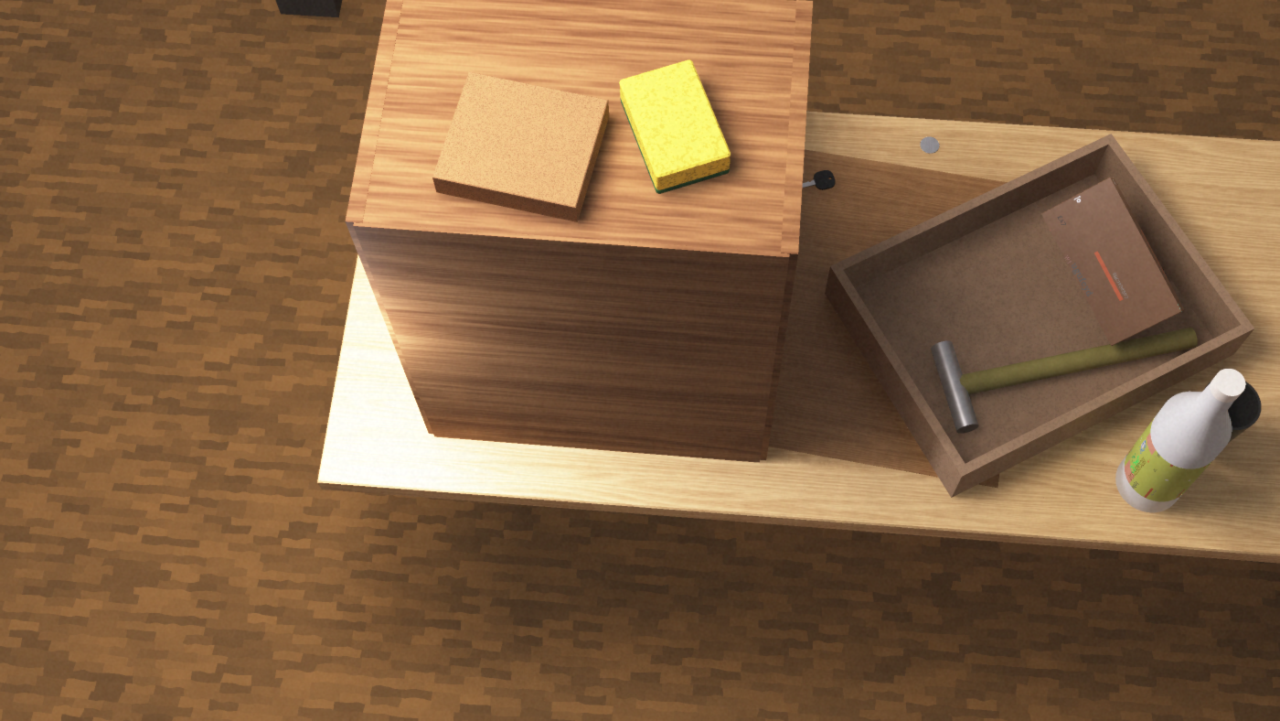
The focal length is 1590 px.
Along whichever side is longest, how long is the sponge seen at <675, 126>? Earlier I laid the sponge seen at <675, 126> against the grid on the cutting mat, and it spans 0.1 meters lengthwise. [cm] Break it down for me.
True span ~ 10.0 cm (given)
There's nothing to calculate: the length is 10.0 cm.
